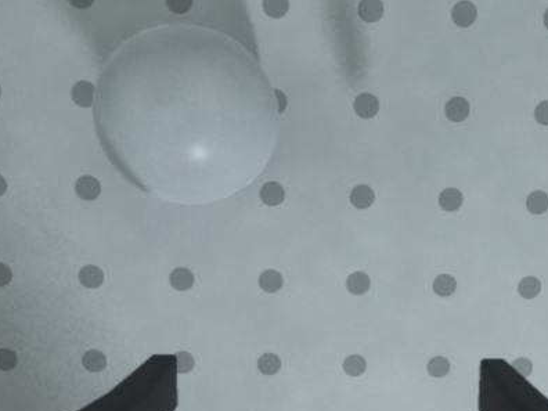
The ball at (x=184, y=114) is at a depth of 12 centimetres.
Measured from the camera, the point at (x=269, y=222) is 18 centimetres away.
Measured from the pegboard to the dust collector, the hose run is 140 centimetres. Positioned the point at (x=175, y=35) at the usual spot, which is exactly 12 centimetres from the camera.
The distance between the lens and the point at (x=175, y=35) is 12 centimetres.
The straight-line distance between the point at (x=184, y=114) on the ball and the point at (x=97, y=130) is 3 centimetres.
